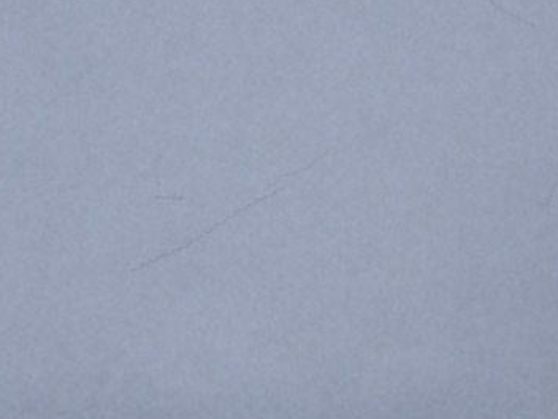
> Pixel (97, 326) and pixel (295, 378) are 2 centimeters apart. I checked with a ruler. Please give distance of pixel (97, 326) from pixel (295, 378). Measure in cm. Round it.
2
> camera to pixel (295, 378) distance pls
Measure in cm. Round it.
10
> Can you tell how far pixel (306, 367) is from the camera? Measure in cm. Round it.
10
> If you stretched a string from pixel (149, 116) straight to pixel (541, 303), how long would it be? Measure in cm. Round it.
4
